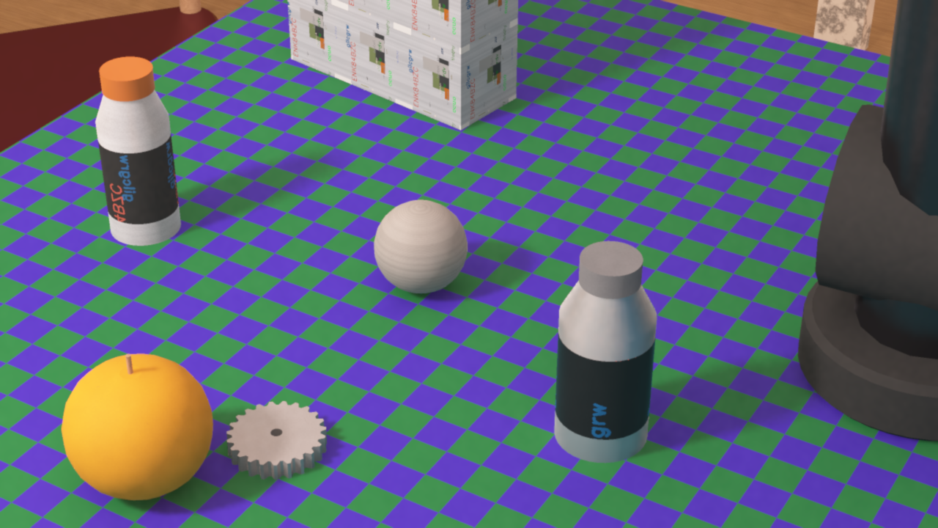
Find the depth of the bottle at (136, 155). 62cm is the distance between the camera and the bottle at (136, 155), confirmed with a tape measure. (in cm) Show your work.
Depth = 62.0 cm (as stated)
No estimate is needed, so the answer is 62.0 cm.
